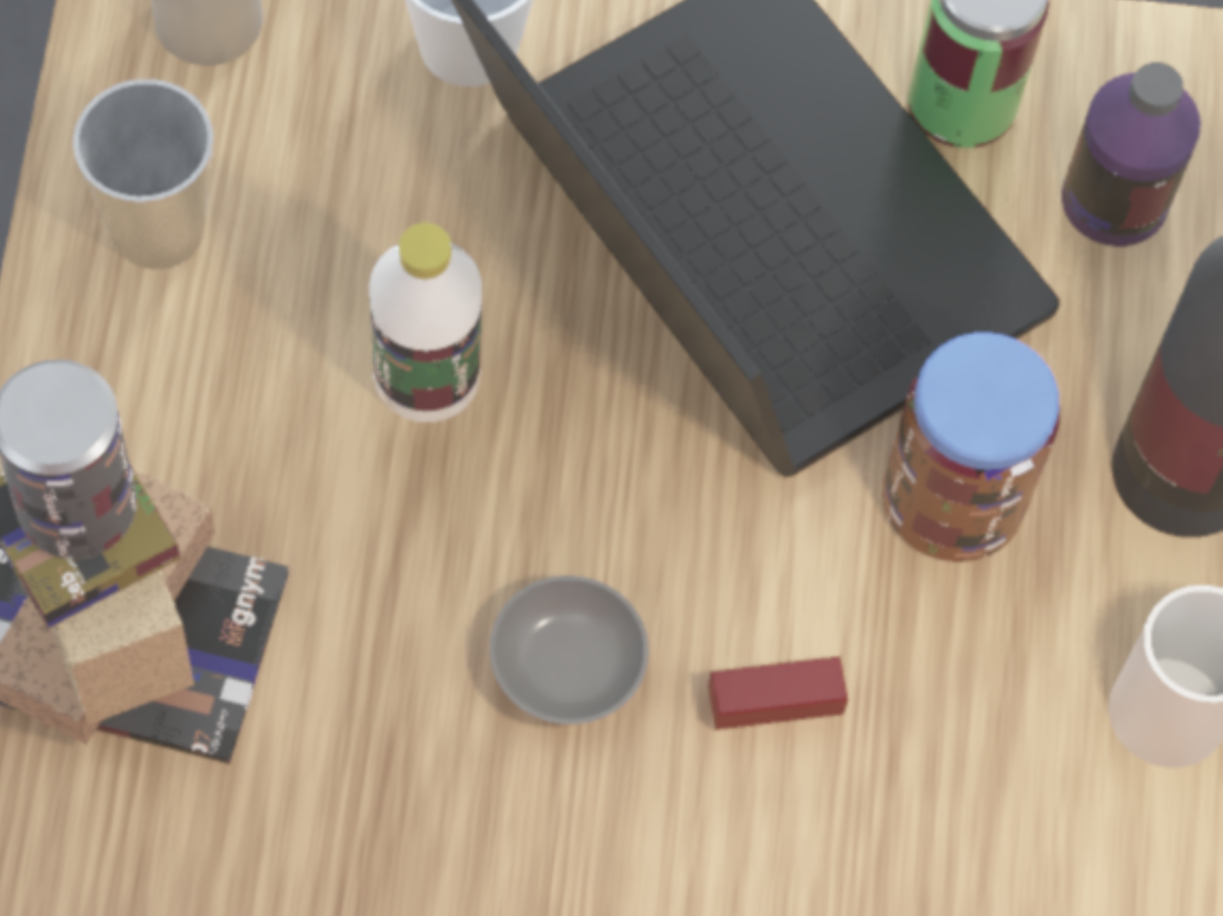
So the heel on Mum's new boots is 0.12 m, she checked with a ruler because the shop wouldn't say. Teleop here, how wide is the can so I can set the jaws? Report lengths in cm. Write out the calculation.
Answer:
Distance ~ 174.2 cm
Endpoints: (5, 472), (124, 446)
Apparent size = sqrt((124 - 5)**2 + (472 - 446)**2) = 122 px
Focal length ~ 3350 px
True size = distance * apparent size / focal length = 174.2 * 122 / 3350 = 6.3 cm
